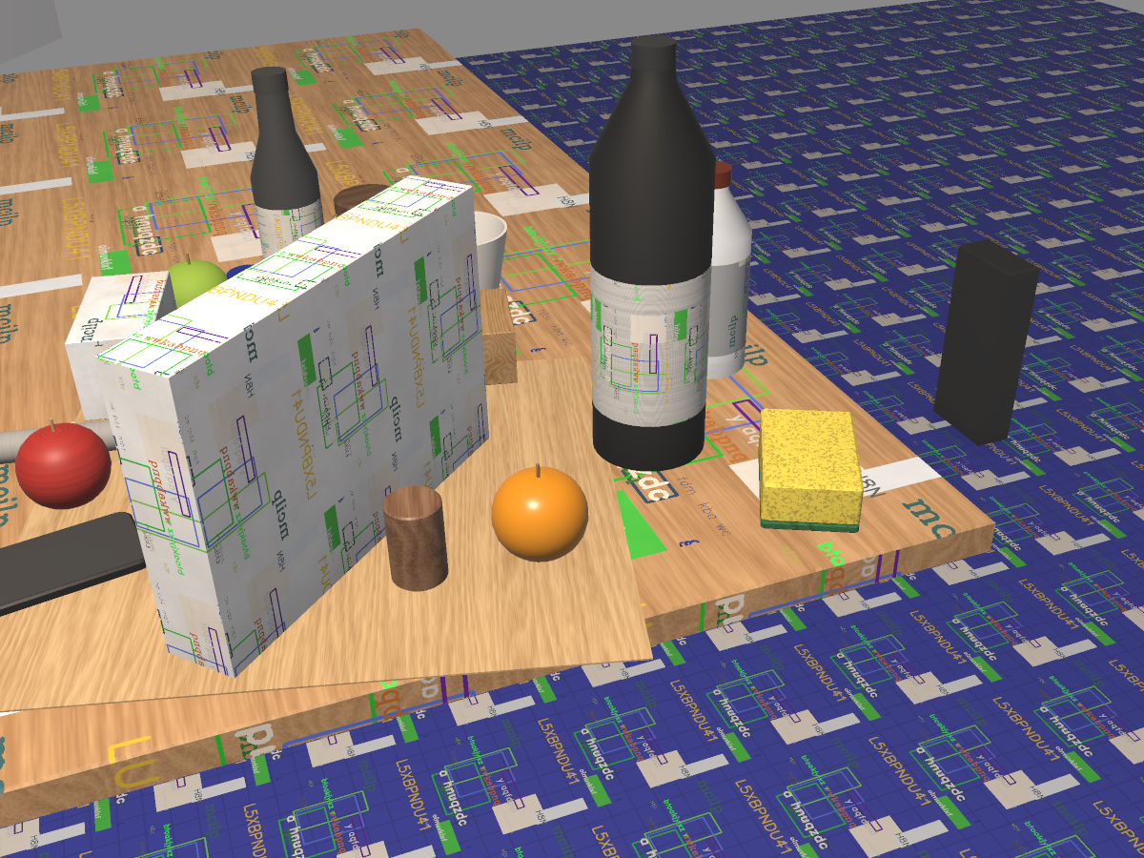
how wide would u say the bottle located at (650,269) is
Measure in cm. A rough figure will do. About 9 cm.
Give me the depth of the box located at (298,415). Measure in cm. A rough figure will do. About 75 cm.
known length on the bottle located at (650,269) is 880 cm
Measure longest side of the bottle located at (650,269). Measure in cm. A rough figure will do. Roughly 32 cm. The 880 cm figure must have the wrong number or unit.
